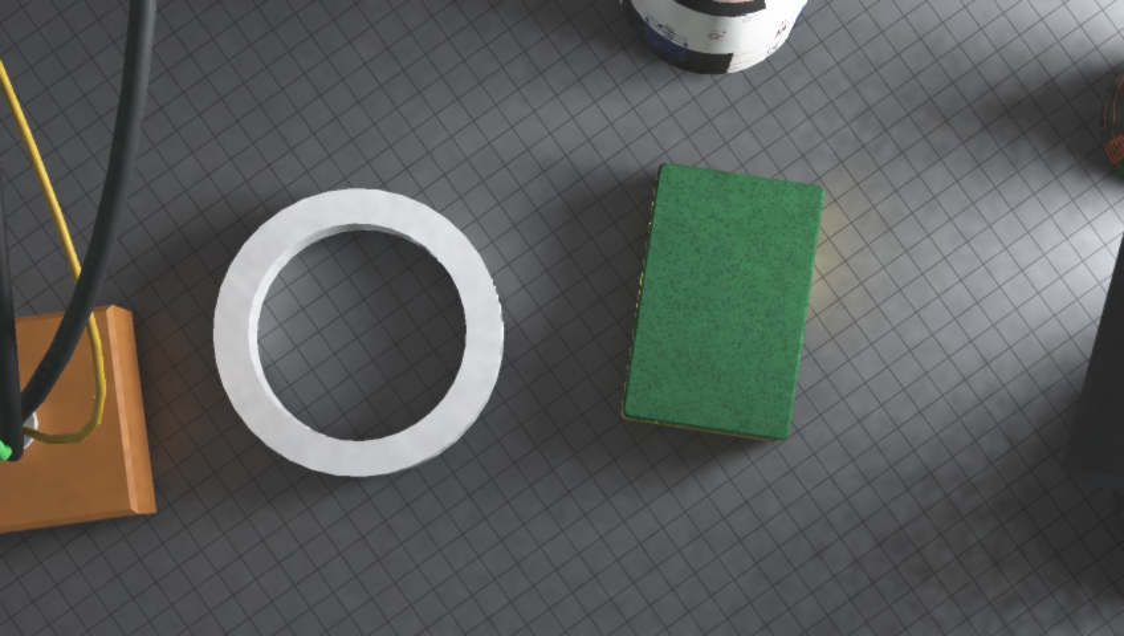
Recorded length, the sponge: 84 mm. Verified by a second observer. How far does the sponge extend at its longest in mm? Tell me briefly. From what you told me, 84 mm.
